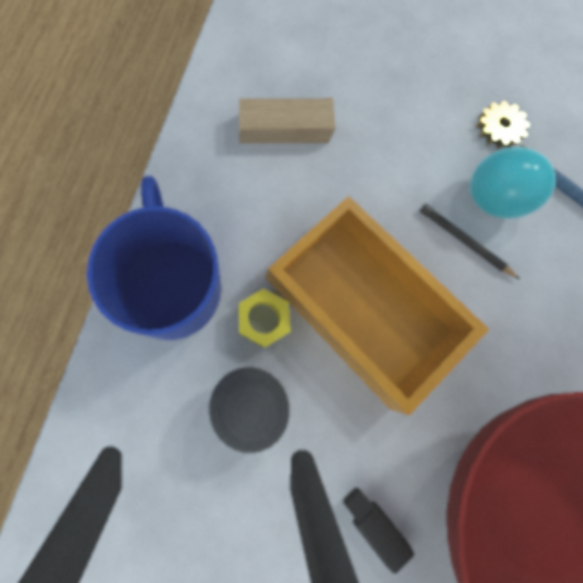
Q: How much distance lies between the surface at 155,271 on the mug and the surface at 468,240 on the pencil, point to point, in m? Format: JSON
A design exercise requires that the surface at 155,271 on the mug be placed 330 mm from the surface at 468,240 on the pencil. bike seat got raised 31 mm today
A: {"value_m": 0.26}
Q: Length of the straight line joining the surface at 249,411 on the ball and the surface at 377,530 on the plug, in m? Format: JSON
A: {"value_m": 0.129}
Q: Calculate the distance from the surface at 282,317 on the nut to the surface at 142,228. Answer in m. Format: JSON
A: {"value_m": 0.124}
